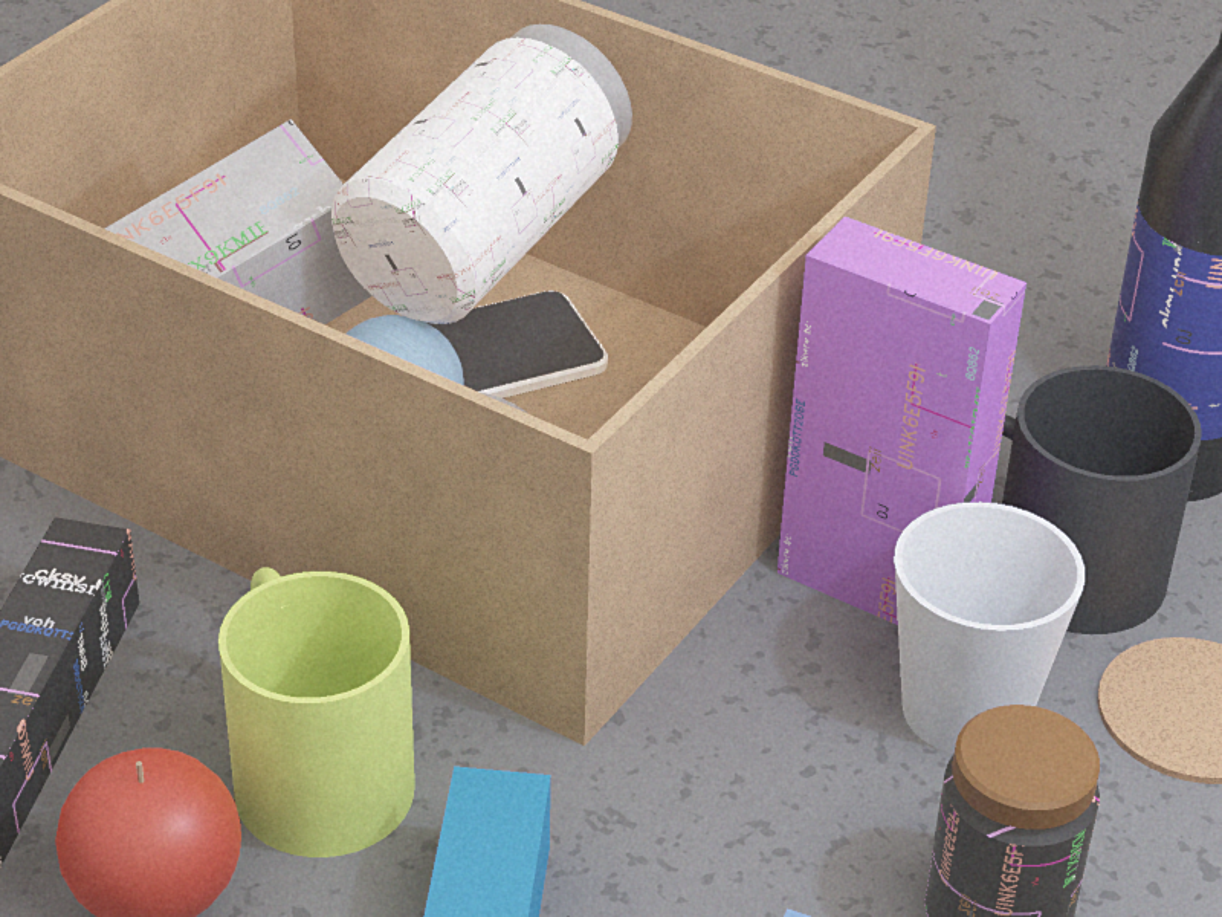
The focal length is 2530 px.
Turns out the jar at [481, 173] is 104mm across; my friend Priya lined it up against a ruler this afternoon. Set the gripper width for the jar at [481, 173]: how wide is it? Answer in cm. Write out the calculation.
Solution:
True size ≈ 10.4 cm, as given
So the width is 10.4 cm.
